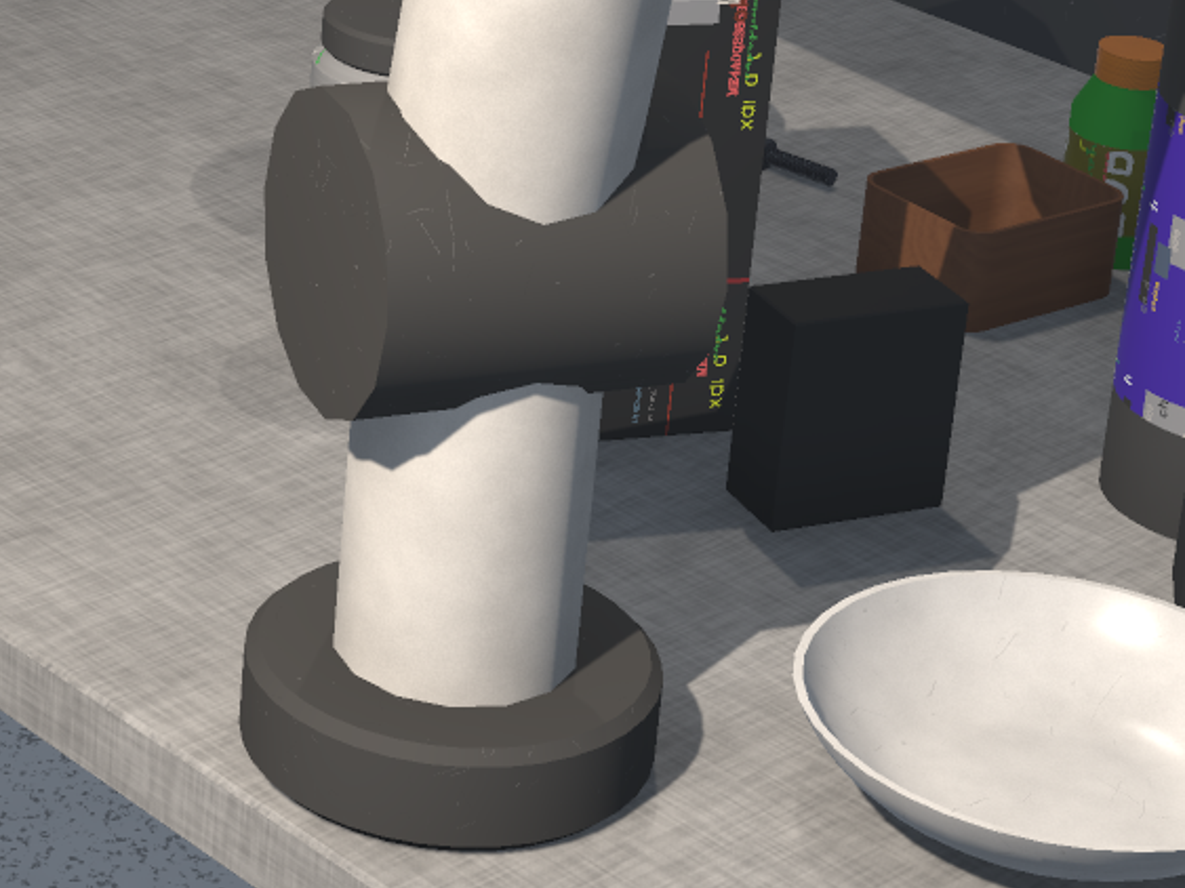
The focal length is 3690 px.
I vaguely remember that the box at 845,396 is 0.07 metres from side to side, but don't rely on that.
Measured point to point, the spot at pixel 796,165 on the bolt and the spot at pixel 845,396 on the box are 0.32 metres apart.
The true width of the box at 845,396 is 0.08 metres.
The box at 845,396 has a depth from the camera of 1.29 metres.
